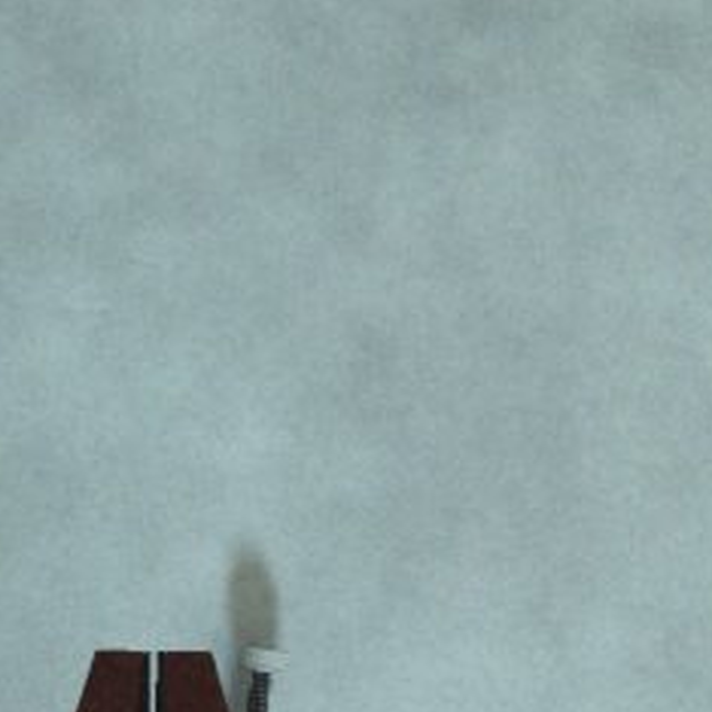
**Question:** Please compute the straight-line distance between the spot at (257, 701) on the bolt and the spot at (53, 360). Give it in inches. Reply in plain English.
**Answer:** The direct distance between the spot at (257, 701) on the bolt and the spot at (53, 360) works out to 3.6 in.

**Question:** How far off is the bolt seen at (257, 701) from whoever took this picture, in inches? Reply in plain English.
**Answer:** The bolt seen at (257, 701) sits 9.5 in from the camera.

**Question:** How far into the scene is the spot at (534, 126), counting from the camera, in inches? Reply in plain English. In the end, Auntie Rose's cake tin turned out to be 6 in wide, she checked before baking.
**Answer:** Seen from the camera, the spot at (534, 126) lies at a depth of 11.7 in.

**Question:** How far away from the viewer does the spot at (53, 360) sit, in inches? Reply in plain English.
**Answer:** The range from the camera to the spot at (53, 360) is 10.1 in.

